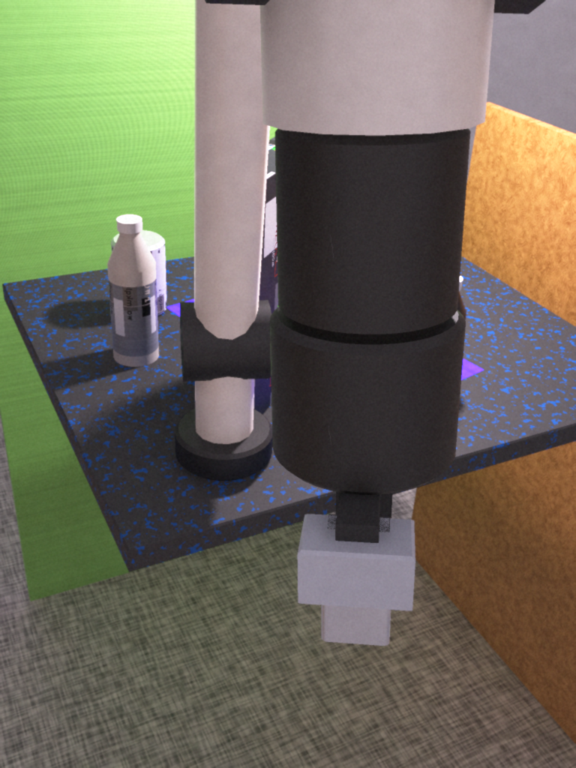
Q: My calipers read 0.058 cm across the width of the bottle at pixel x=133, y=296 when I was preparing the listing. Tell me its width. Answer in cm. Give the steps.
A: 0.058 cm can't be right, so I'll go by the picture.
Distance ≈ 104.1 cm
Edge pixels: (109, 291), (156, 289)
Size in the image = sqrt((156 - 109)^2 + (291 - 289)^2) = 47 px
Focal length ≈ 830 px
True size = distance * size in the image / focal length = 104.1 * 47 / 830 = 5.9 cm
